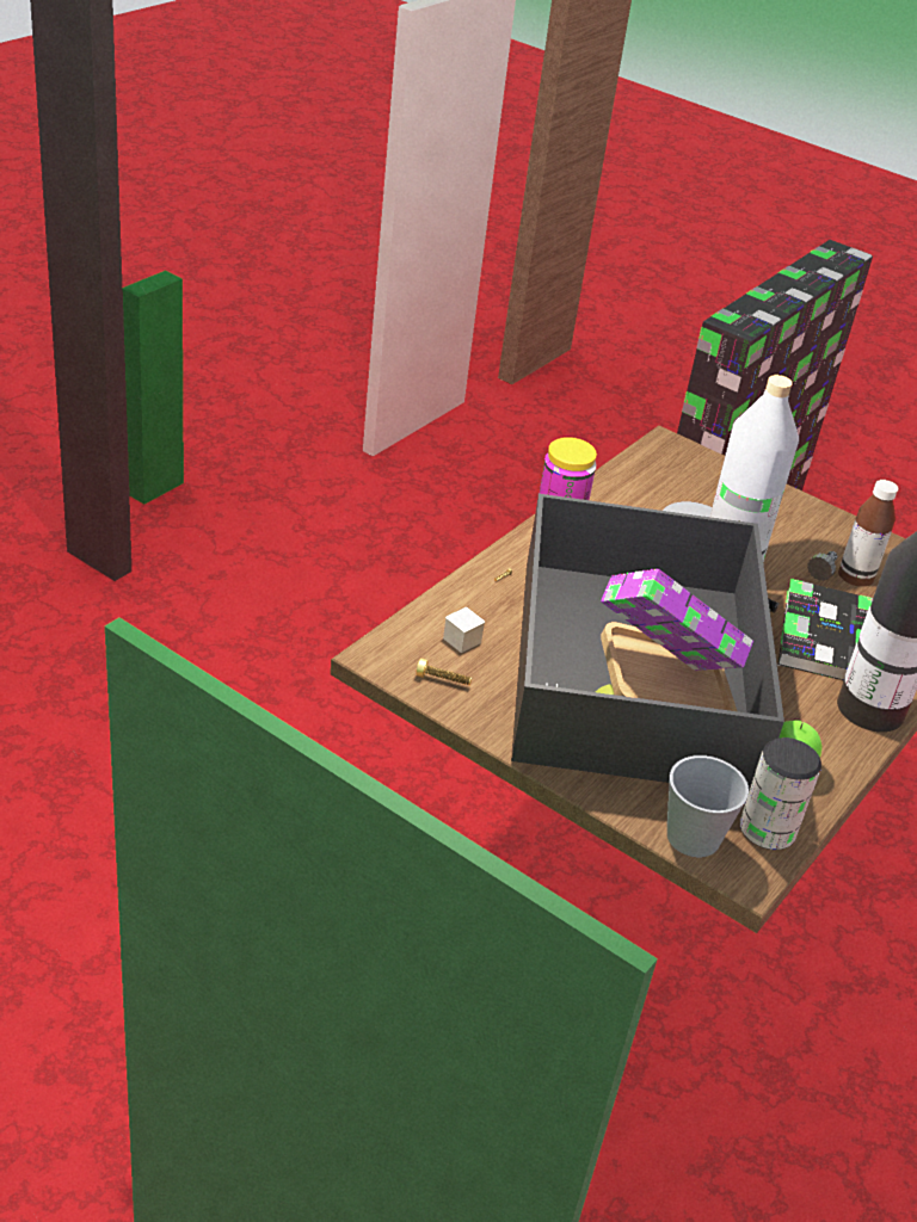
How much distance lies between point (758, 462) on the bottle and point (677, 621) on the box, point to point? about 0.33 metres
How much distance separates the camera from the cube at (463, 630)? about 1.92 metres
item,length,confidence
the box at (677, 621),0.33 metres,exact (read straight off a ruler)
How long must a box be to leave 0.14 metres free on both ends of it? 0.61 metres
